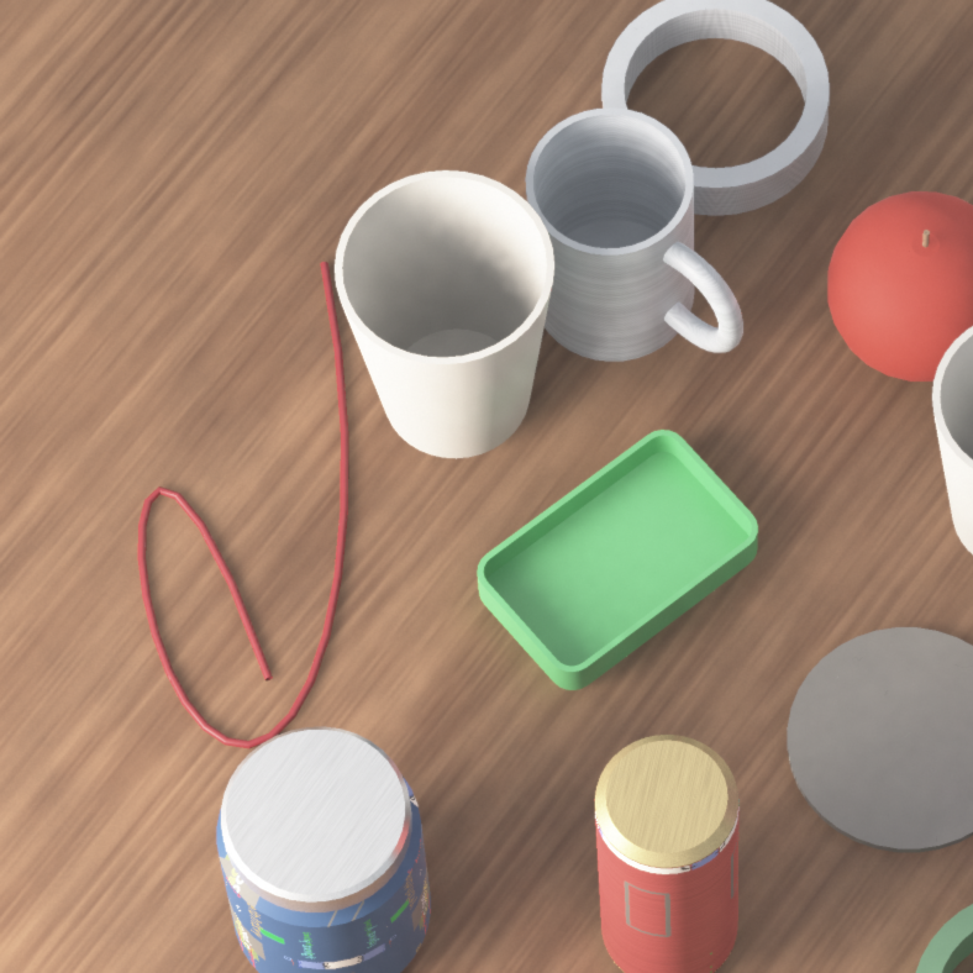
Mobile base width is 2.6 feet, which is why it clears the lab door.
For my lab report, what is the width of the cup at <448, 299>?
0.3 feet

